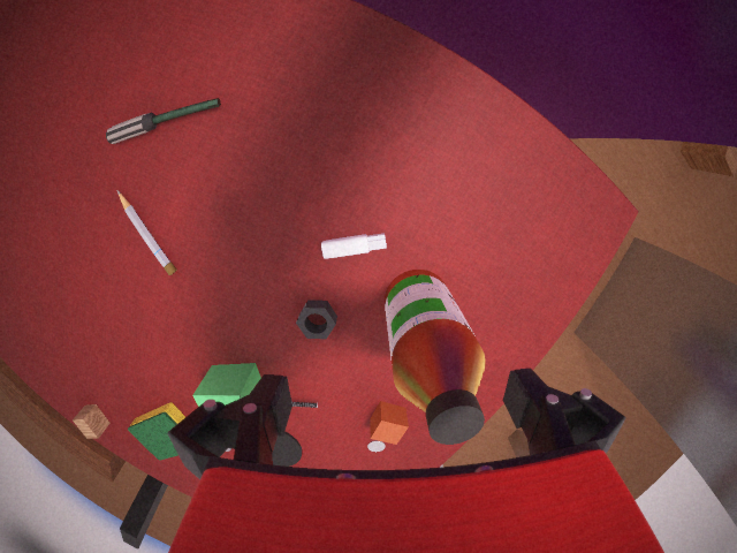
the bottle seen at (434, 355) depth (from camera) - 7 in
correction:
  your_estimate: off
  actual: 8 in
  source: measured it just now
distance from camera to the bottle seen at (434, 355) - 8 in
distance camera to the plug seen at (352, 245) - 12.1 in
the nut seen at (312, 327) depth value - 13.6 in
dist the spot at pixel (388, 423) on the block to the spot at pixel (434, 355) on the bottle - 8 in
